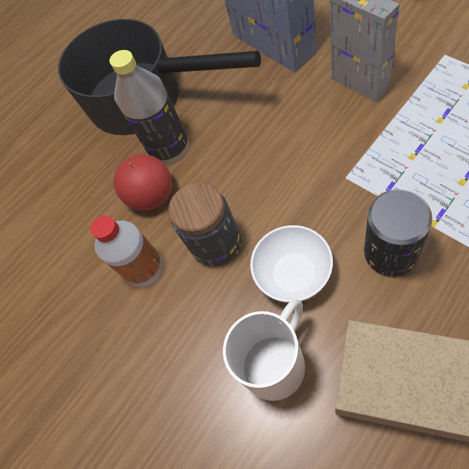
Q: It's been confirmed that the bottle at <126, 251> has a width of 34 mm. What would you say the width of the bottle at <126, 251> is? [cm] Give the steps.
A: Real size ≈ 3.4 cm (your figure)
There's nothing to calculate: the width is 3.4 cm.
